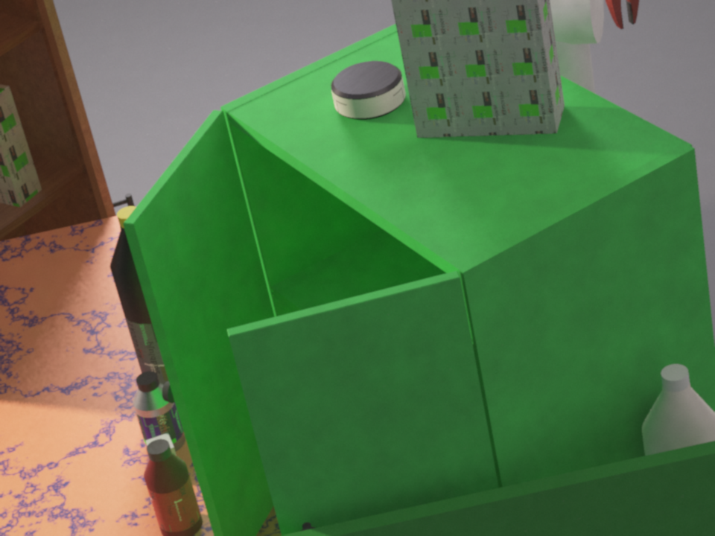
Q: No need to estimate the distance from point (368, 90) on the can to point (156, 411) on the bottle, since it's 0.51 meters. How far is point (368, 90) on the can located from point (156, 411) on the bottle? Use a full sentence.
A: The 3D distance between point (368, 90) on the can and point (156, 411) on the bottle comes to 0.51 meters.
